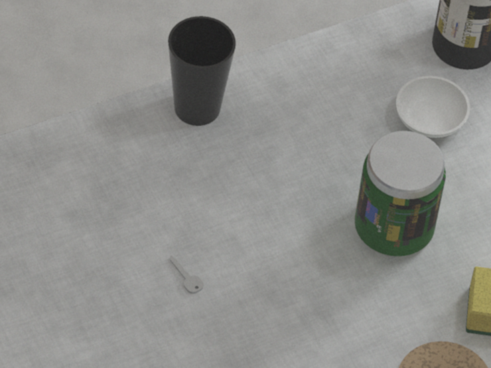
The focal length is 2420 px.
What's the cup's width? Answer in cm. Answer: 6 centimetres
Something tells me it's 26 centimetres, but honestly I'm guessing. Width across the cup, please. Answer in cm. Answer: 6 centimetres
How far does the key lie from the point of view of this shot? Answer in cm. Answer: 254 centimetres
